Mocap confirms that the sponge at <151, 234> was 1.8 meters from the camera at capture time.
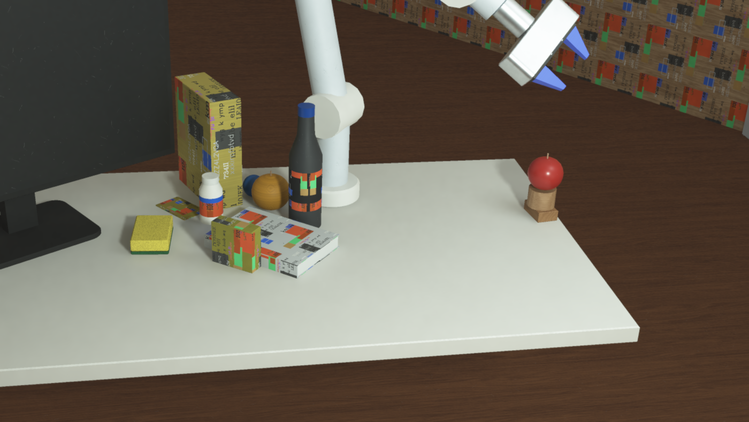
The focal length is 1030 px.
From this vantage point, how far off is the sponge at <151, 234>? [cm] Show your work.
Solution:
Depth ≈ 180.0 cm (given)
No estimate is needed, so the answer is 180.0 cm.
